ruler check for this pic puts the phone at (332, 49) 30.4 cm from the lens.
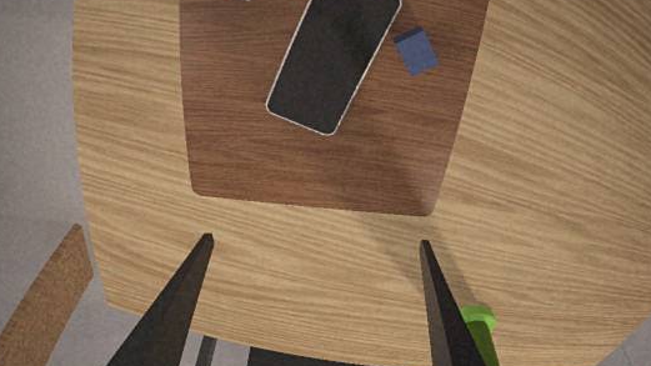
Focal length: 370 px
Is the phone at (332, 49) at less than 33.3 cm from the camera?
yes

